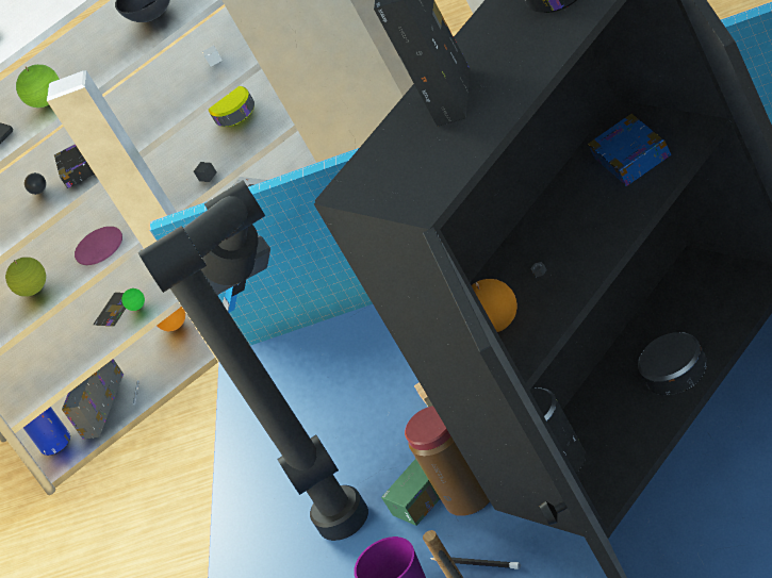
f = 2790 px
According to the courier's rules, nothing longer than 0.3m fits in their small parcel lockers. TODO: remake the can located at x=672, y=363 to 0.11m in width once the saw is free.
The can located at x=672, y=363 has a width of 0.08m.
